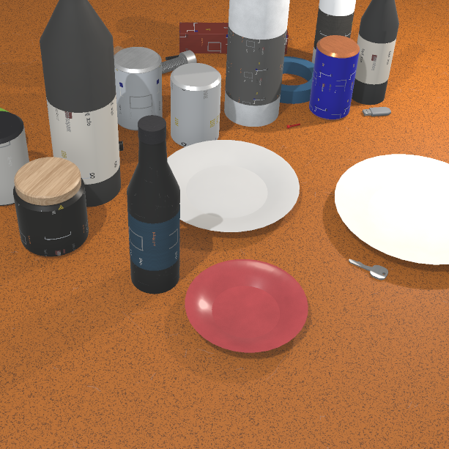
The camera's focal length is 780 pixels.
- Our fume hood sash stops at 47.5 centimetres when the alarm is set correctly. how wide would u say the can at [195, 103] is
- 7.2 centimetres.
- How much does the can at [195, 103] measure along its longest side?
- 11.8 centimetres.
